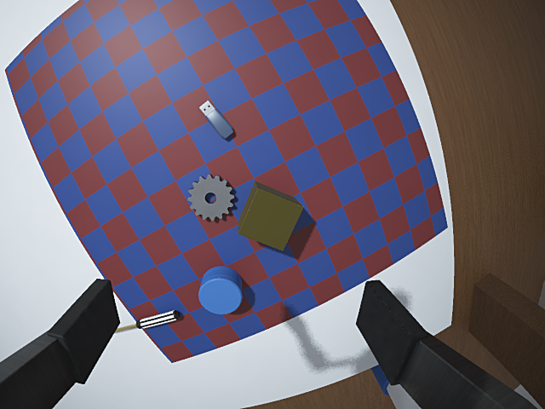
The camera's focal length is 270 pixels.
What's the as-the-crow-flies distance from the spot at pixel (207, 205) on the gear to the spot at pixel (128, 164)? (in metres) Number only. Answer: 0.099
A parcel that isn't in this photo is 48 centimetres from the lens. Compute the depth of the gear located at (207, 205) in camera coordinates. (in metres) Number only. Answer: 0.272
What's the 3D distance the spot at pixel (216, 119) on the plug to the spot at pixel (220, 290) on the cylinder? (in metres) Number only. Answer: 0.176
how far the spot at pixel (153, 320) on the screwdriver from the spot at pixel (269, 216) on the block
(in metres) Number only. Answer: 0.202
